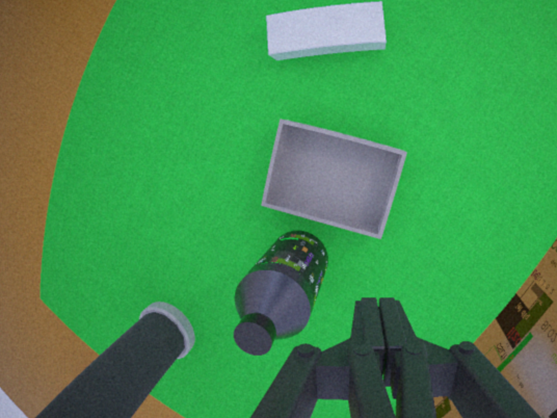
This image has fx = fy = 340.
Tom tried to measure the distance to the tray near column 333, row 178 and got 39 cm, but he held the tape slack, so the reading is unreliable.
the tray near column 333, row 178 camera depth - 35 cm
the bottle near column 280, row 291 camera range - 26 cm
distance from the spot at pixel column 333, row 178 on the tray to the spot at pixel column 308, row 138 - 5 cm
